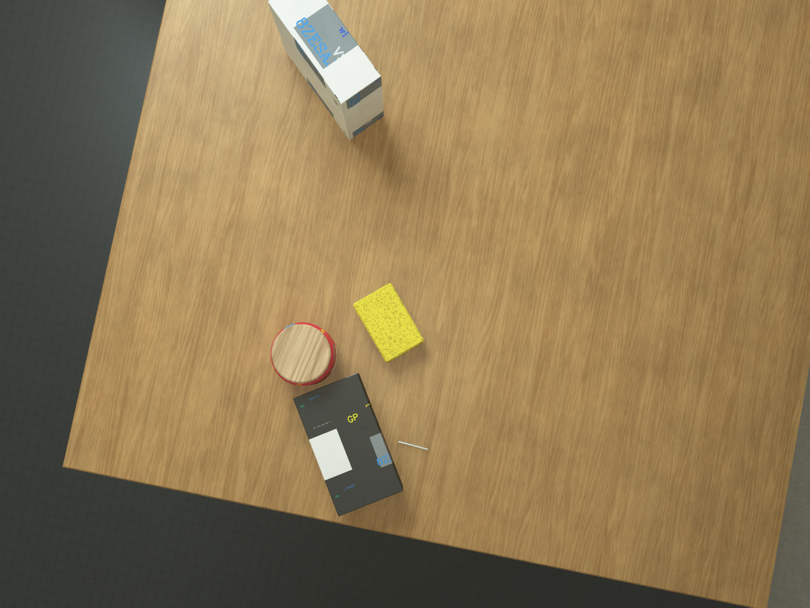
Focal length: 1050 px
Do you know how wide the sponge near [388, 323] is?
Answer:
6 centimeters.
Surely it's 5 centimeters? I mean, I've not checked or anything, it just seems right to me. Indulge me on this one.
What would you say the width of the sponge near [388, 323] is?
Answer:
6 centimeters.
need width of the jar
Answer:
9 centimeters.
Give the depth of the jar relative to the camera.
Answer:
136 centimeters.
